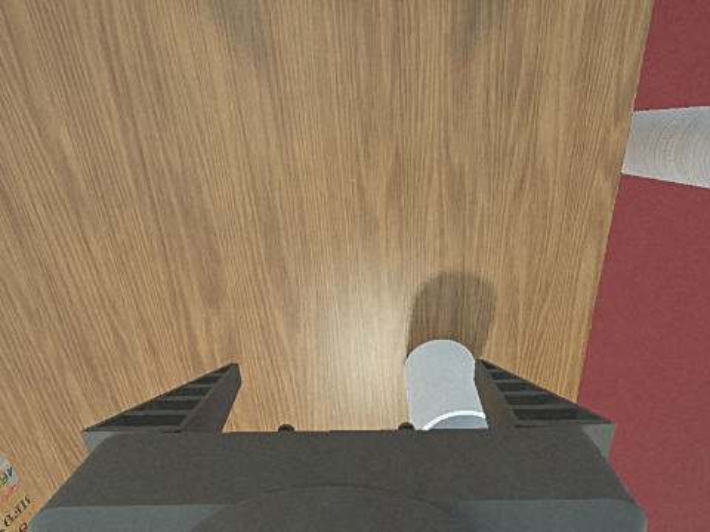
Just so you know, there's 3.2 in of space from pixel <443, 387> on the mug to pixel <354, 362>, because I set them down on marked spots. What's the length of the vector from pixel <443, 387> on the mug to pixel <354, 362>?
3.2 in
